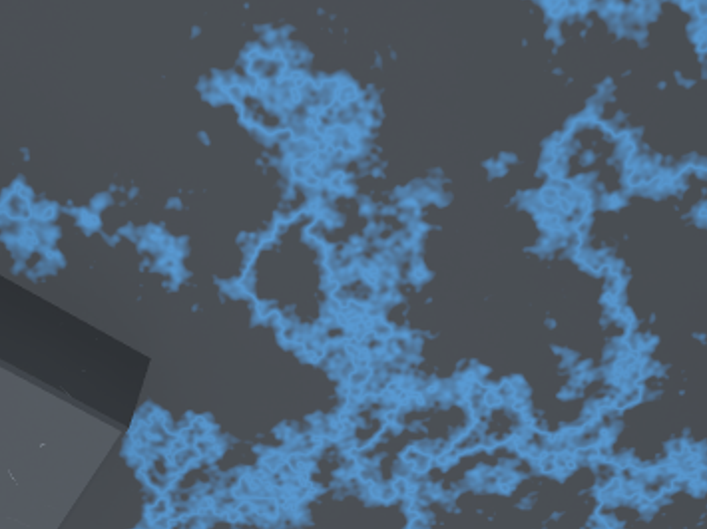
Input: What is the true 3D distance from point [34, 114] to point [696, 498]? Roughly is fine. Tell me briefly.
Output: Estimated: 6 inches.
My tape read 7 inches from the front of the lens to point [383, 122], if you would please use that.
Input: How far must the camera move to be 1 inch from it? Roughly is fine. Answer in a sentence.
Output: Going by the figure you gave, it's 6 inches.
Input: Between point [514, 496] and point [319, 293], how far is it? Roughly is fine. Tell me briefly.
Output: Straight line: 2 inches.
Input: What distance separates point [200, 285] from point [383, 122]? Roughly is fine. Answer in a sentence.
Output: I get 2 inches.
